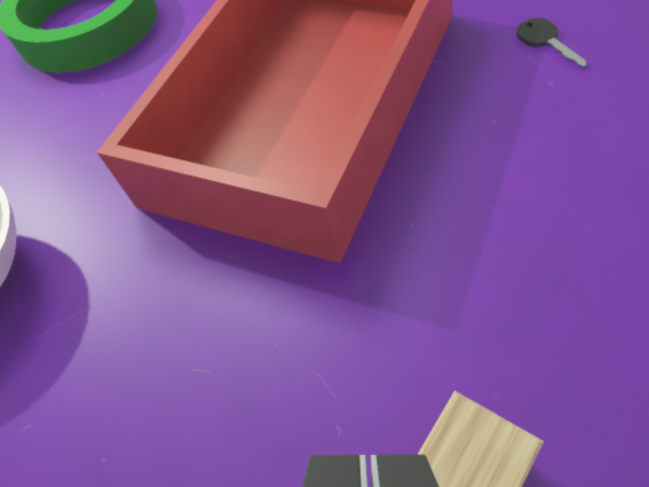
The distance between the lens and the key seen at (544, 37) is 336 mm.
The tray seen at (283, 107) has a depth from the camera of 337 mm.
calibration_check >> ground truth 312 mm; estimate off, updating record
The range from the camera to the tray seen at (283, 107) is 312 mm.
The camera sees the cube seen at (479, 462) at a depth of 170 mm.
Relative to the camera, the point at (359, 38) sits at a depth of 335 mm.
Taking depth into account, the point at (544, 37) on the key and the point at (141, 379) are 269 mm apart.
